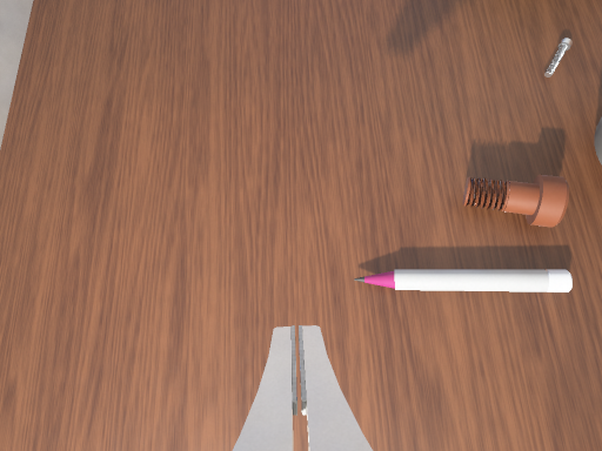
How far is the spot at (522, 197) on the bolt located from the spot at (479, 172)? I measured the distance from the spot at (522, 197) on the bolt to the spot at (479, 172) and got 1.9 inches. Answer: 1.9 inches
